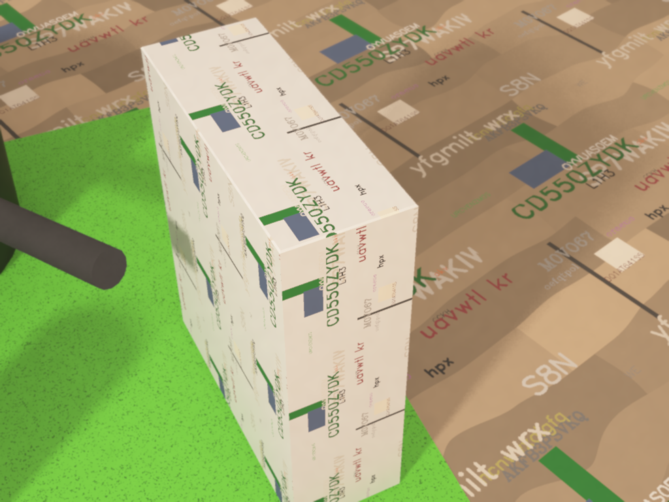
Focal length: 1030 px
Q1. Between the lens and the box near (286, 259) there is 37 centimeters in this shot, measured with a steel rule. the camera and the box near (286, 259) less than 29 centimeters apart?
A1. No

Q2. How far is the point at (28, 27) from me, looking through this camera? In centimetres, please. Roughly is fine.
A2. 83 centimeters

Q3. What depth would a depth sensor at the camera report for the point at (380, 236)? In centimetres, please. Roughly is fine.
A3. 39 centimeters

